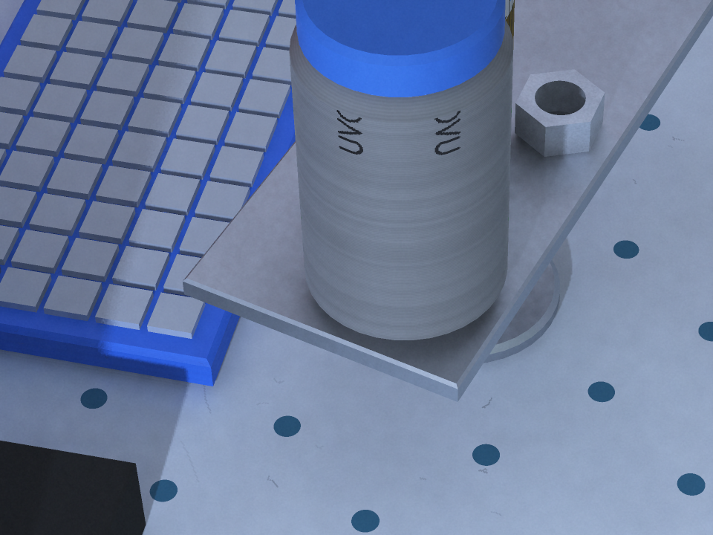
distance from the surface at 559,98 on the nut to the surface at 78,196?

19cm

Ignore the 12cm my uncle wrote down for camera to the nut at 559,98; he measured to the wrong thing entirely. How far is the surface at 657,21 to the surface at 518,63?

5.3cm

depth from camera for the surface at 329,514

73.3cm

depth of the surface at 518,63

75.8cm

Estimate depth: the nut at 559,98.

73.7cm

